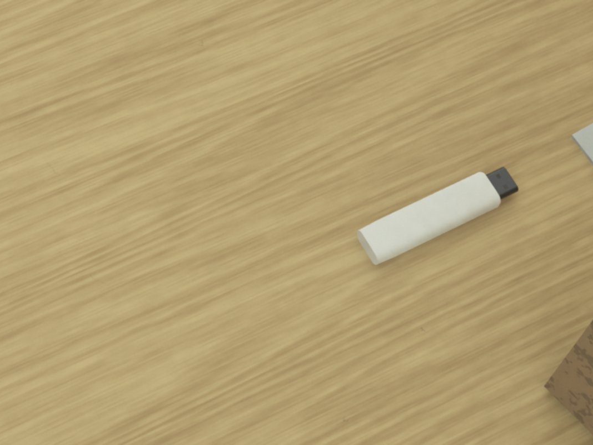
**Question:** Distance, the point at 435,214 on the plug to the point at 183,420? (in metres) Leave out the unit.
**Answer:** 0.09

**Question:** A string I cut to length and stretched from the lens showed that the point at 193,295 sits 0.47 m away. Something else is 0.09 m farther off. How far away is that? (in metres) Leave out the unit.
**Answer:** 0.56

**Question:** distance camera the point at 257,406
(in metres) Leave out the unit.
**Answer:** 0.459

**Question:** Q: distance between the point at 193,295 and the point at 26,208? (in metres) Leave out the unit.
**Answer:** 0.05

